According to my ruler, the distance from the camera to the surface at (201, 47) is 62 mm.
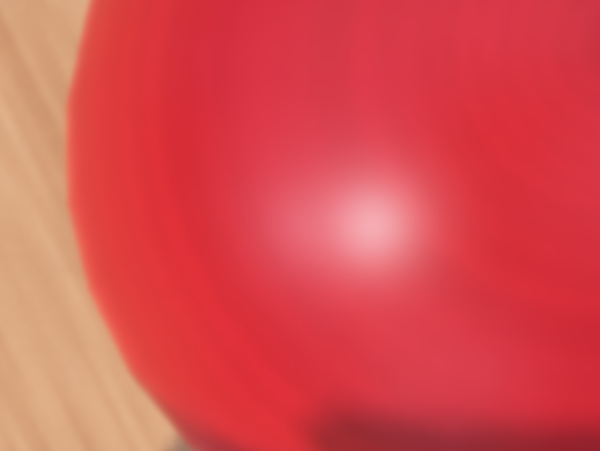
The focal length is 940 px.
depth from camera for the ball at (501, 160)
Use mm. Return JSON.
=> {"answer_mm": 55}
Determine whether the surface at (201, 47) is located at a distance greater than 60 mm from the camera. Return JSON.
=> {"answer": true}
